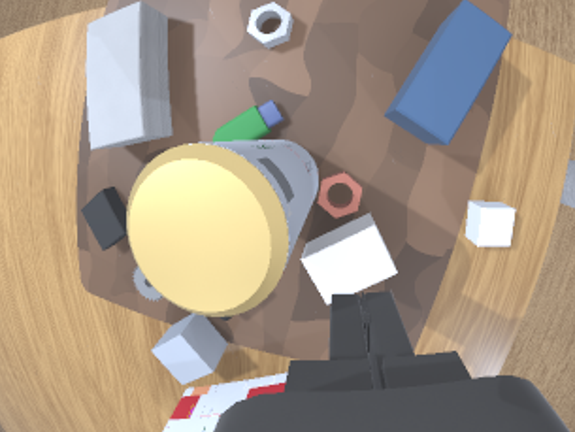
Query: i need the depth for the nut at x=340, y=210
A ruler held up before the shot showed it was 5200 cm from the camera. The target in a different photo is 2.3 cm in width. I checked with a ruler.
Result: I think there's been a mix-up: it looks like 20.1 cm, not 5200 cm.
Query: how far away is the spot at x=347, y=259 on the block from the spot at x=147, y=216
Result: 12.9 cm
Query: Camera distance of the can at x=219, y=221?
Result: 8.5 cm
